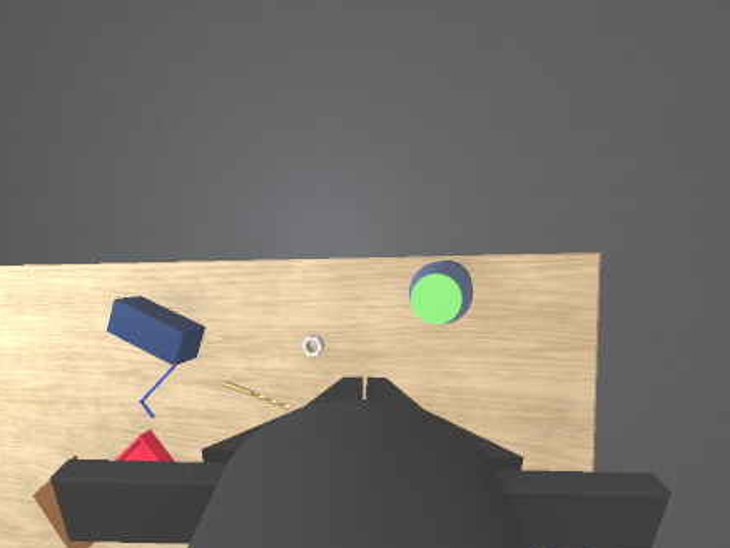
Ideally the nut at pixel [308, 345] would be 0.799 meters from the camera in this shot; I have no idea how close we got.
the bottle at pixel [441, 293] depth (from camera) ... 0.22 meters
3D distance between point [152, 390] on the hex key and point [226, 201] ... 0.842 meters
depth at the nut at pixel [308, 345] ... 0.385 meters
